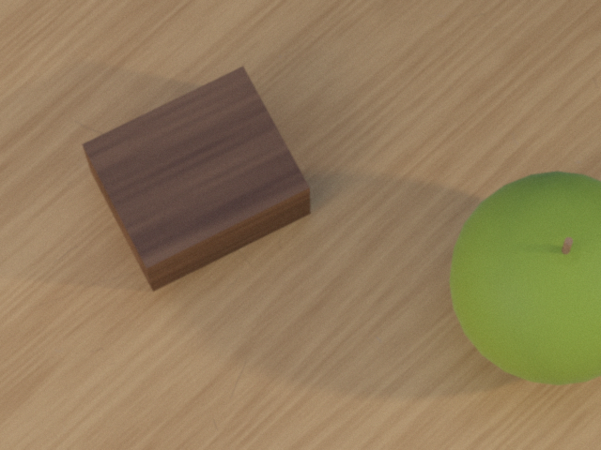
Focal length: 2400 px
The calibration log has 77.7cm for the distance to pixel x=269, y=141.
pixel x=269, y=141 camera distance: 77.7cm
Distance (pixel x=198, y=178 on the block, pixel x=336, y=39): 7.9cm
